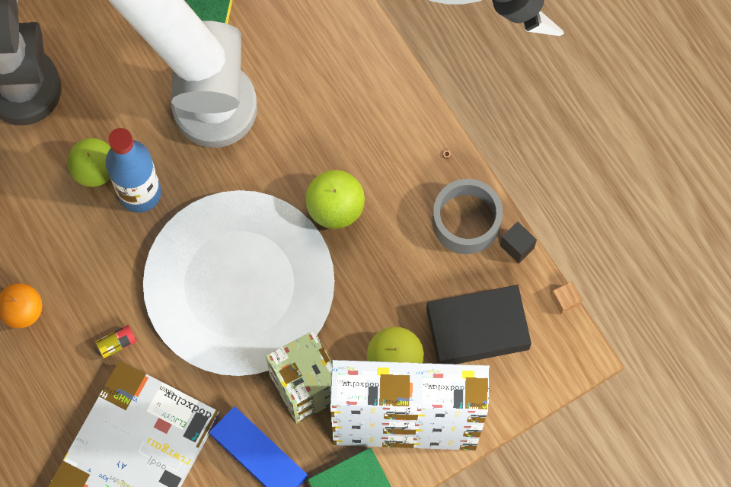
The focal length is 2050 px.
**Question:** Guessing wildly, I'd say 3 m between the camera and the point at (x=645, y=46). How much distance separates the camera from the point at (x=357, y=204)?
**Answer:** approximately 2.76 m

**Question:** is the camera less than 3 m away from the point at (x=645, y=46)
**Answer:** no

